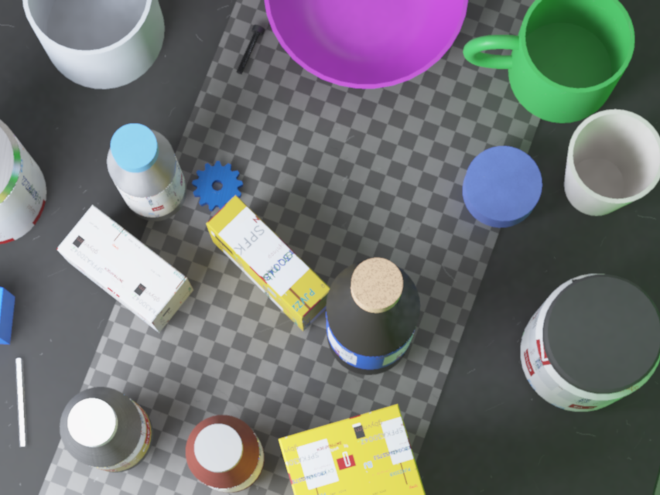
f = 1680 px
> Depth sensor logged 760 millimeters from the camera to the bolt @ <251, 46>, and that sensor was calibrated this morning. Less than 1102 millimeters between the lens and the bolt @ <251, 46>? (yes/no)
yes
